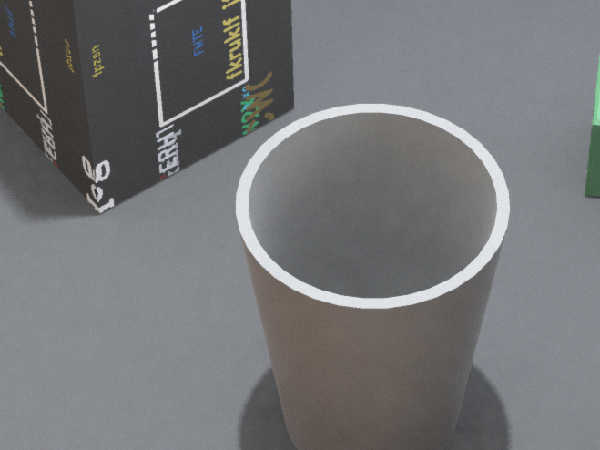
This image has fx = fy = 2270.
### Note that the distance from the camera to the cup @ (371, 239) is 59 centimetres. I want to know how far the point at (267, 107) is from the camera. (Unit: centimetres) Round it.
67 centimetres

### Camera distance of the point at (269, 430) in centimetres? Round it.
60 centimetres

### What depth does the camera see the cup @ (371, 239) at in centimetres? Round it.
59 centimetres

